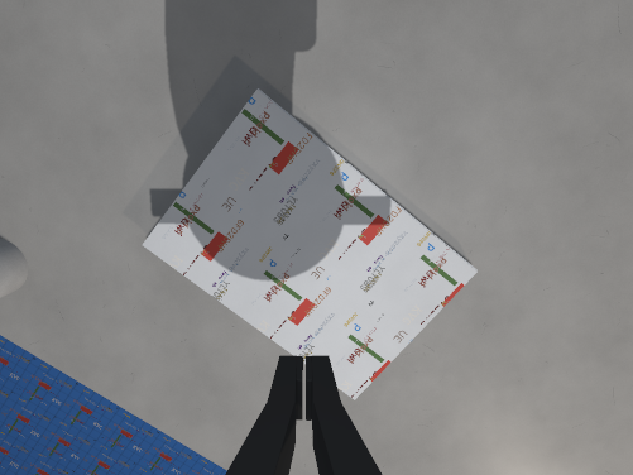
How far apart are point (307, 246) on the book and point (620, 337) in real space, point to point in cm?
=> 23.2 cm
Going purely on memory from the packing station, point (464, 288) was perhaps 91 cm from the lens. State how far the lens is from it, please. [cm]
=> That's 24.5 cm.
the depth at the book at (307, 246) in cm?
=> That's 22.2 cm.
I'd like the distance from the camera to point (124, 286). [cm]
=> Looks like 23.6 cm.
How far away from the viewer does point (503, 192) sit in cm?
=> About 22.8 cm from the camera.
